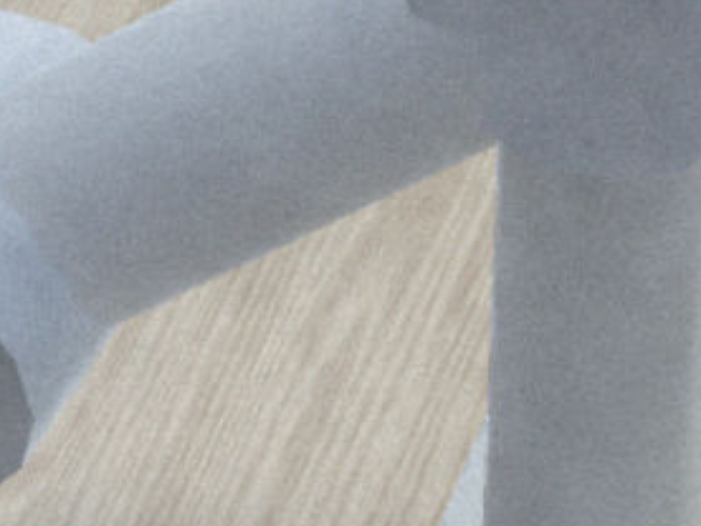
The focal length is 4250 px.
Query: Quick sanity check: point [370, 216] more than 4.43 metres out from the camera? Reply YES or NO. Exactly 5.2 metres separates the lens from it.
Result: YES
